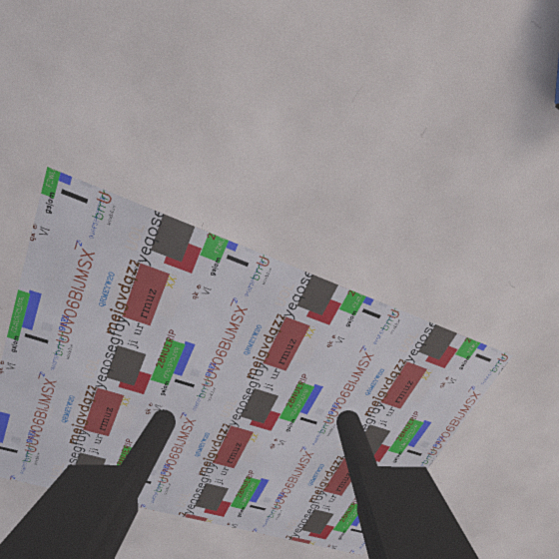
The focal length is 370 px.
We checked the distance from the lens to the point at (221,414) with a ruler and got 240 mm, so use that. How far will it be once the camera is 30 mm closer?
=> 210 mm.
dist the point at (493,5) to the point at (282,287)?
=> 168 mm.
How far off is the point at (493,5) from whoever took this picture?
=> 169 mm.
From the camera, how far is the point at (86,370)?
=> 219 mm.
